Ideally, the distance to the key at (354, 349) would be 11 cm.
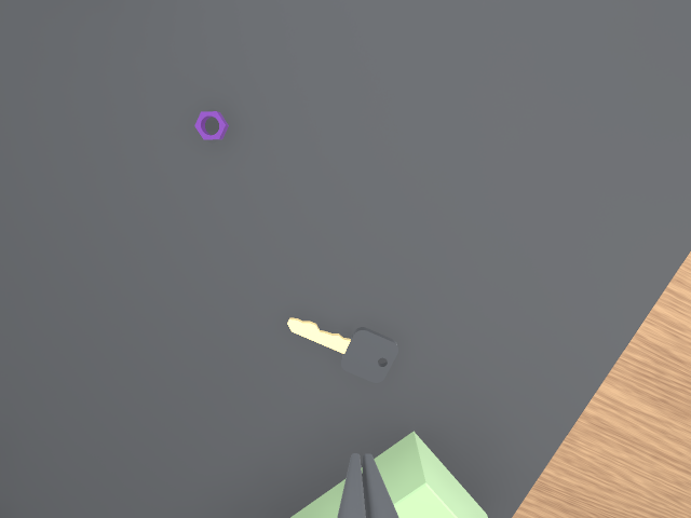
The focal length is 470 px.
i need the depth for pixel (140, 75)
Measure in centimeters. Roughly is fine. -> 17 cm
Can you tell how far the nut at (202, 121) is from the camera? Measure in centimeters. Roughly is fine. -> 17 cm
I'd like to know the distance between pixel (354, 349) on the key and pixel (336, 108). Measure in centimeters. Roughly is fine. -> 9 cm
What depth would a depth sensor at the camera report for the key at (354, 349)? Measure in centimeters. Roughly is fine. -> 19 cm
